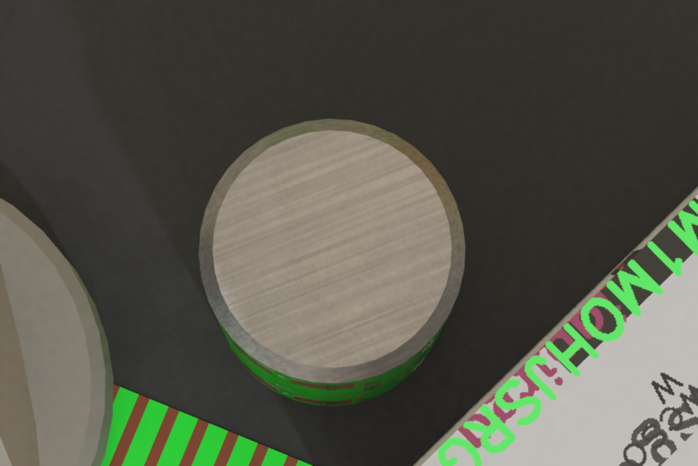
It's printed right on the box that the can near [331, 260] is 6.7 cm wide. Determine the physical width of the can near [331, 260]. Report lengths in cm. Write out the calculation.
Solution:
Real span ~ 6.7 cm, as given
There's nothing to calculate: the width is 6.7 cm.
